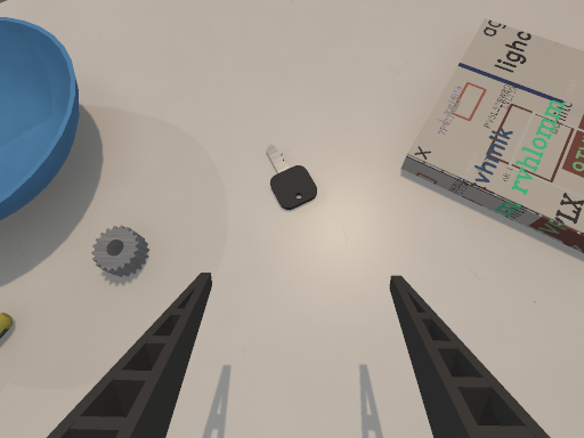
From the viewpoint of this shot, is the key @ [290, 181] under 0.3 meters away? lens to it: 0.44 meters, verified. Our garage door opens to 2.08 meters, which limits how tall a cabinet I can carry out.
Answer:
no
